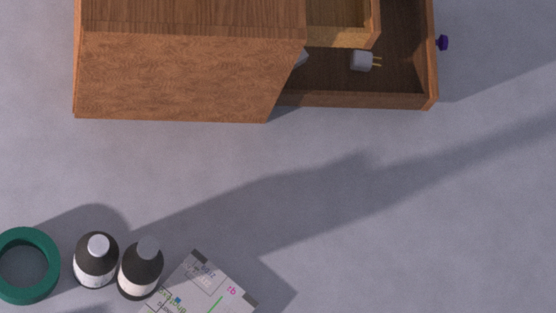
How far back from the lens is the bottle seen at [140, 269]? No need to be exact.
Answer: About 2m.
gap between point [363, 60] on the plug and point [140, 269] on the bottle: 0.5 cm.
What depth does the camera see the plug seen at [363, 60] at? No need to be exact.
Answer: About 2.2m.
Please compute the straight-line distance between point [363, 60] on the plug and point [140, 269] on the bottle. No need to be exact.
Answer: Roughly 0.5m. The 0.5 cm figure must have the wrong number or unit.
